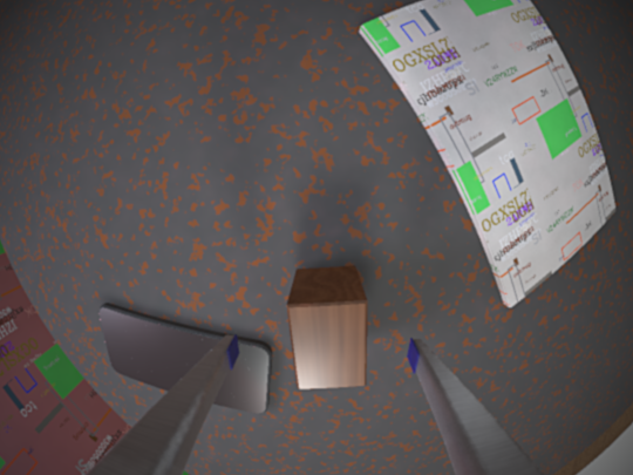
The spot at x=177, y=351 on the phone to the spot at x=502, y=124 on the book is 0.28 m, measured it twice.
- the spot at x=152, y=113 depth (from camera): 0.159 m
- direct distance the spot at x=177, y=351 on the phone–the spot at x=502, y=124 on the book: 0.28 m
